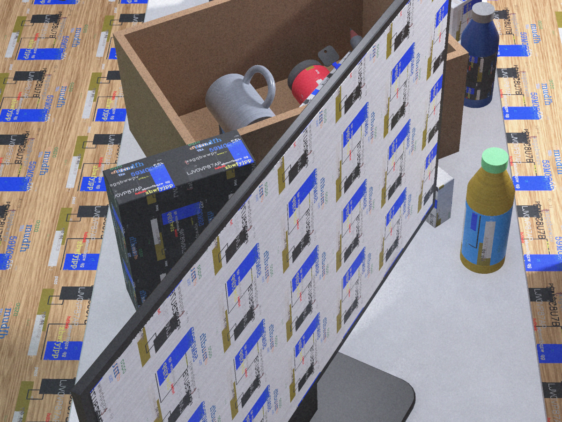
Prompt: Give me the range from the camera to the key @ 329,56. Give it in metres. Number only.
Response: 1.578

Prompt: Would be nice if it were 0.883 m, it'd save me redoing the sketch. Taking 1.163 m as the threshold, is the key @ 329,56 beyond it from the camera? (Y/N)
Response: Y

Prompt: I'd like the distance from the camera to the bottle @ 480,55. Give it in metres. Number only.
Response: 1.591

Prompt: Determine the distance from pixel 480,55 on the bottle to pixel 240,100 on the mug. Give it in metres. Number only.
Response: 0.336

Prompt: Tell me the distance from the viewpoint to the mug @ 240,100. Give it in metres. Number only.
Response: 1.53

